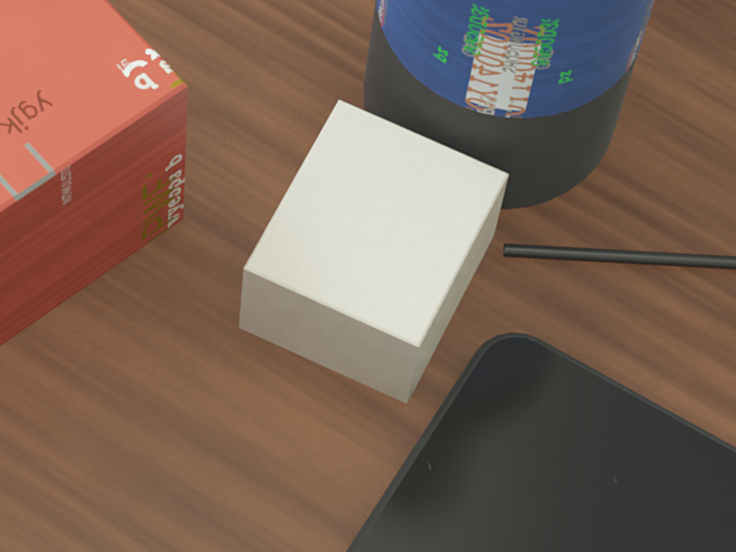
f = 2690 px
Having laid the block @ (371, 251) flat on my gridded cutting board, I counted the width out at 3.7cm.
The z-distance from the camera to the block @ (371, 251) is 45.9cm.
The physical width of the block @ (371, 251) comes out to 3.7cm.
